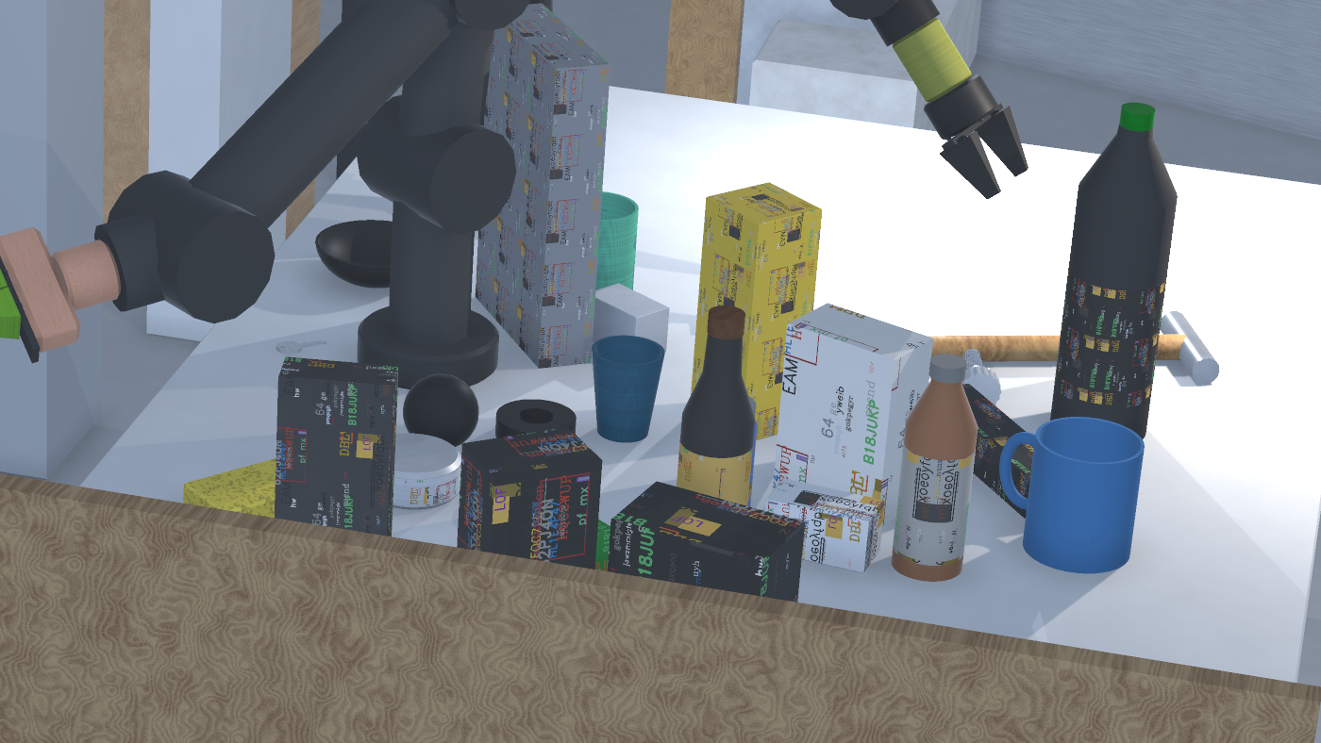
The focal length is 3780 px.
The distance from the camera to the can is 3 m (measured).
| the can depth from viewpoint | 3 m |
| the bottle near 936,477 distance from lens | 2.9 m |
